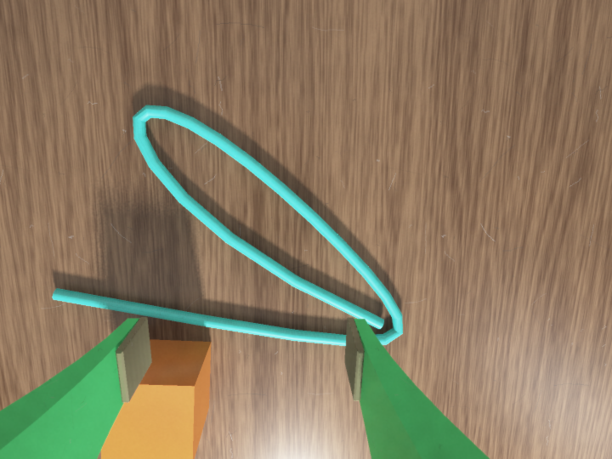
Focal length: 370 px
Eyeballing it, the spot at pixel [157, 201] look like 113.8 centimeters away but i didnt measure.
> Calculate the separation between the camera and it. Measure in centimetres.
21.3 centimeters
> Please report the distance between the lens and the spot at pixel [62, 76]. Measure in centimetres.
19.7 centimeters
